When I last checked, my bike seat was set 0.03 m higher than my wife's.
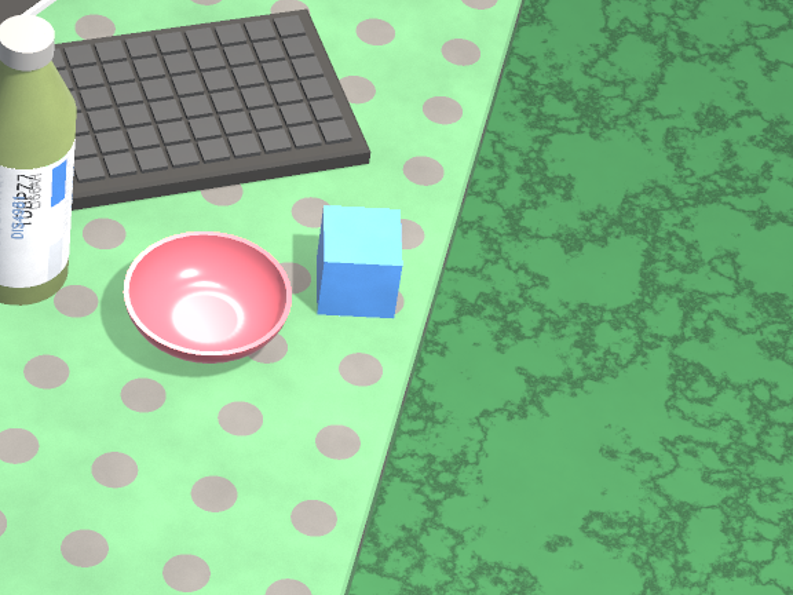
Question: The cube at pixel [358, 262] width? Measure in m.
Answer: About 0.05 m.

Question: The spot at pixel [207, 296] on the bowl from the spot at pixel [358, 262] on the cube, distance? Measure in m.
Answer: About 0.09 m.

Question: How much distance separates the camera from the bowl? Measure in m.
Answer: About 1.76 m.

